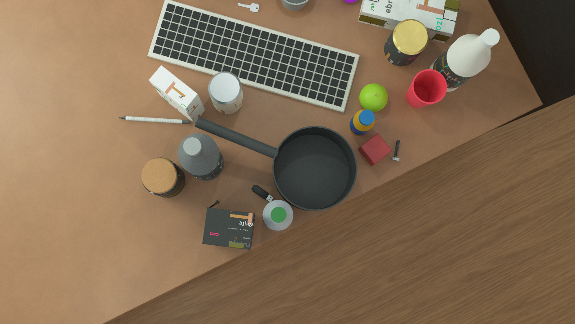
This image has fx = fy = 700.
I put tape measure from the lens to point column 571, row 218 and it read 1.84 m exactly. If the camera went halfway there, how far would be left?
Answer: 0.92 m.
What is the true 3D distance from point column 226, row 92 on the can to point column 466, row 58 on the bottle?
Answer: 0.4 m.
